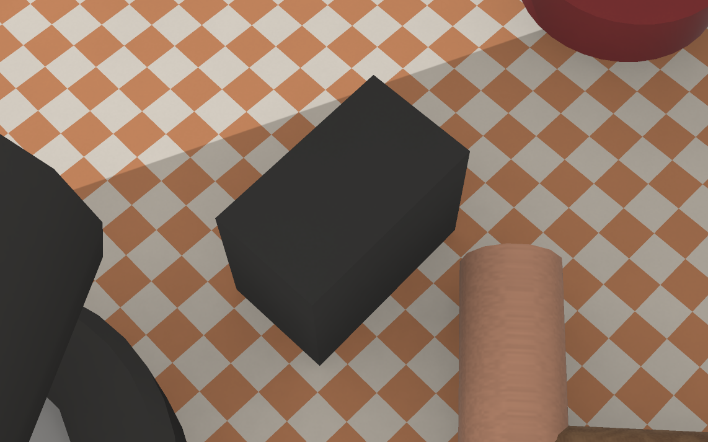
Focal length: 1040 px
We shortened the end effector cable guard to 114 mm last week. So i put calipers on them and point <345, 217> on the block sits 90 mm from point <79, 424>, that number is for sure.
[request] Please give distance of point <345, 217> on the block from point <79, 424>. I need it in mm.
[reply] 90 mm.
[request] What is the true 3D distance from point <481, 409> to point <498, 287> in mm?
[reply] 36 mm.
